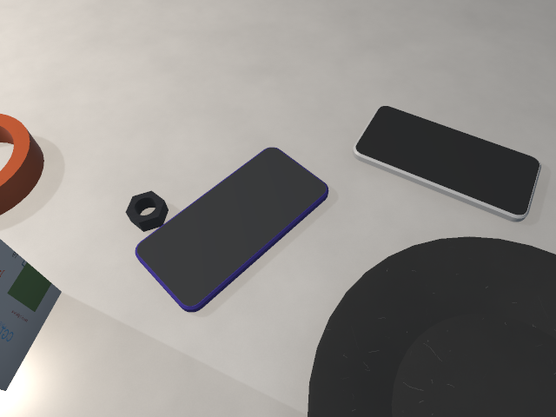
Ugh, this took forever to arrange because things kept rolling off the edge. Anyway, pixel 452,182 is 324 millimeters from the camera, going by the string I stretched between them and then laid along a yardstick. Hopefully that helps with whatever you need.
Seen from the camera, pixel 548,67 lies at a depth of 413 millimeters.
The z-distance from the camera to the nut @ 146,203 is 320 millimeters.
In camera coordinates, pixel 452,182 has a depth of 324 millimeters.
